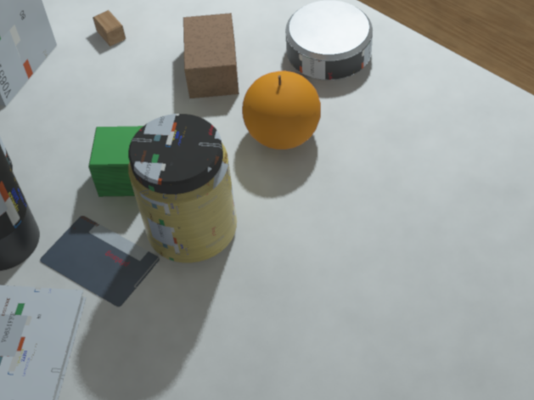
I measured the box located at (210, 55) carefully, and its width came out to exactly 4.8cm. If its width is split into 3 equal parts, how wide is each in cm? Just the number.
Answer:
1.6
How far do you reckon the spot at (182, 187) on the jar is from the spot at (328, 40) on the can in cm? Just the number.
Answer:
25.9
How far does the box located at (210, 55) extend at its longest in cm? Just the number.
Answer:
8.1
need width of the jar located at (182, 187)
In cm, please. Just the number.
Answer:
7.2
